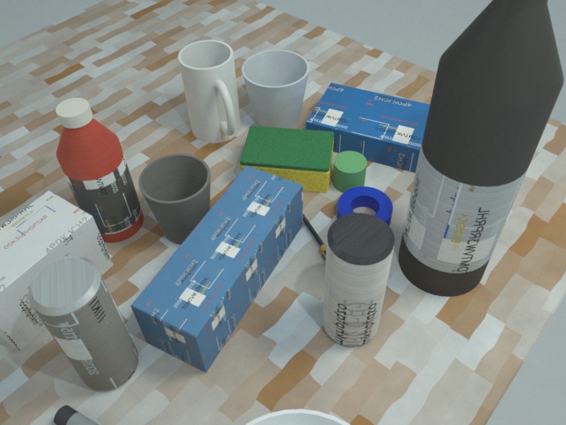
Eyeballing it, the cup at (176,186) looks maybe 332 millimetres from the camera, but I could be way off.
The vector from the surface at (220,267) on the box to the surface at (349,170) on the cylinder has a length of 209 millimetres.
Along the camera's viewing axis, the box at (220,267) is 488 millimetres out.
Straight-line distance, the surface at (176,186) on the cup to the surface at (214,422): 259 millimetres.
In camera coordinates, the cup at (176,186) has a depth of 599 millimetres.
